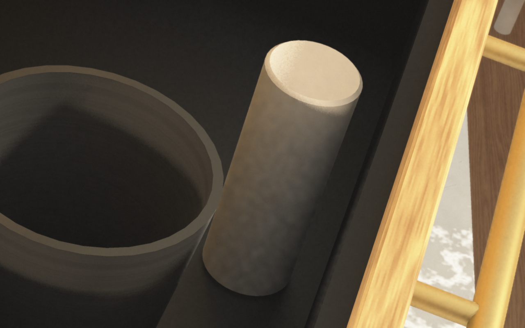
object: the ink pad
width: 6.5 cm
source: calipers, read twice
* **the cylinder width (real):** 3.2 cm.
